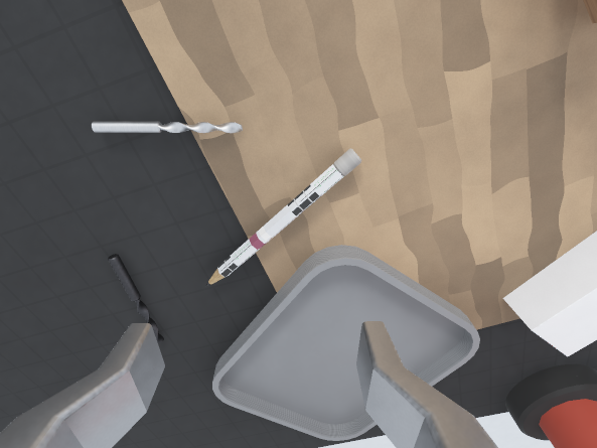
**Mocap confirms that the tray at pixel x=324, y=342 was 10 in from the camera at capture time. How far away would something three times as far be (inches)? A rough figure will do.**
30

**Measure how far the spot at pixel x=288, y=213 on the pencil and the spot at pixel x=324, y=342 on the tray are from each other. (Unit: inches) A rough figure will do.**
5

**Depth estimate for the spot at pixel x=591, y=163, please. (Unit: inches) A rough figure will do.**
8

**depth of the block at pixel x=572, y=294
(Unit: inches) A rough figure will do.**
8

